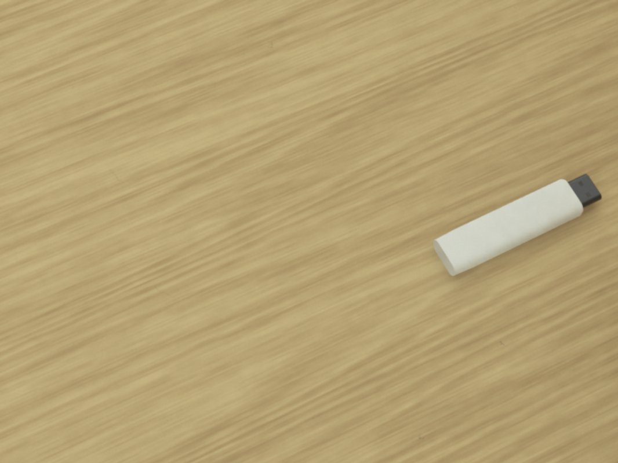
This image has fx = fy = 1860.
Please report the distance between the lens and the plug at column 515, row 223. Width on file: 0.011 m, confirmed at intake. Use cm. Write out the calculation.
True size ≈ 1.1 cm (from the question)
Opposite edges: (509, 203), (527, 240)
Size in pixels = sqrt((527 - 509)^2 + (240 - 203)^2) = 41 px
Depth = focal length * true size / size in pixels = 1860 * 1.1 / 41 = 49.9 cm
